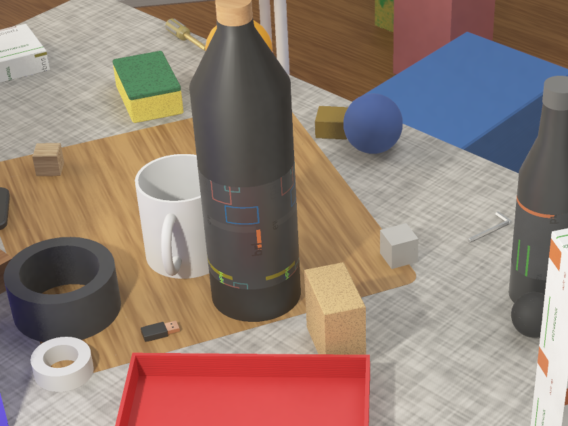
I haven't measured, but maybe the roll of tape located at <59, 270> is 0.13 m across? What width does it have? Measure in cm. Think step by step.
Distance from the camera: about 121.1 cm
Opposite edges: (8, 298), (117, 280)
Size in pixels = sqrt((117 - 8)^2 + (298 - 280)^2) = 110 px
Focal length: about 1280 px
Real size = distance from the camera * size in pixels / focal length = 121.1 * 110 / 1280 = 10.4 cm
